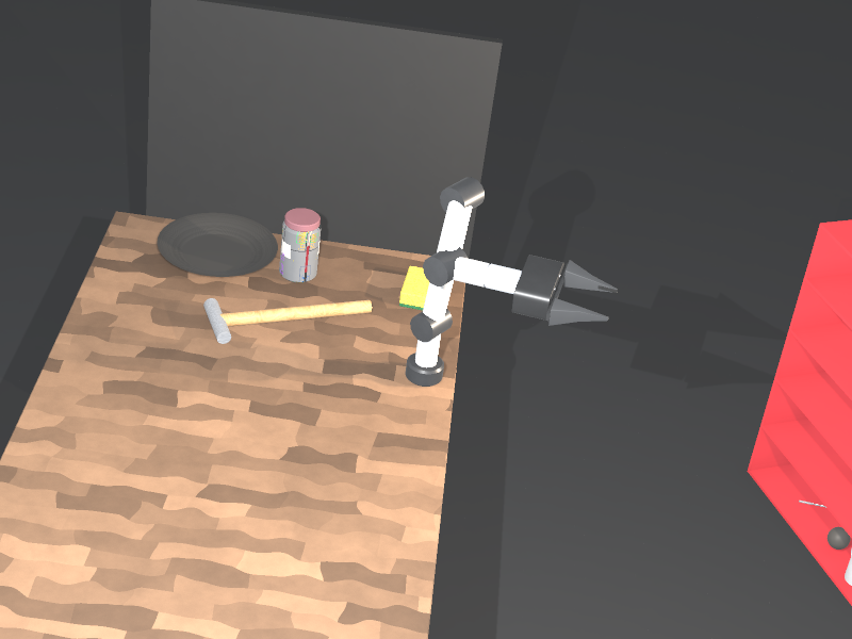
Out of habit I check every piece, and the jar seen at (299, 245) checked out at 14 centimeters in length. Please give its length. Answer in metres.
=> 0.14 m
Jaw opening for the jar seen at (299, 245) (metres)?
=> 0.07 m
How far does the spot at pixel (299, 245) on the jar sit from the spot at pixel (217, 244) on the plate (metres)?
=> 0.21 m
